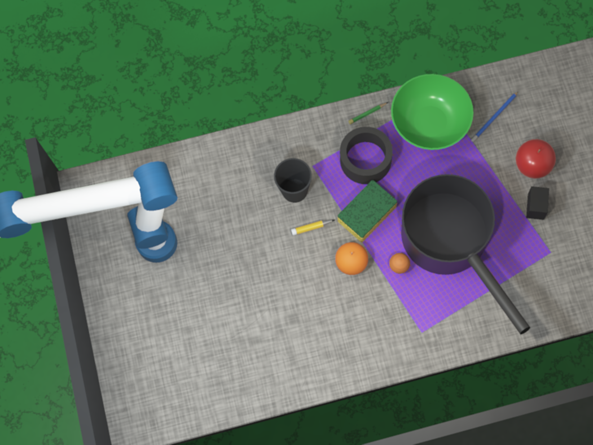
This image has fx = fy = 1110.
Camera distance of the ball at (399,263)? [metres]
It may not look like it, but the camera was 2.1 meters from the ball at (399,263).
2.1 meters

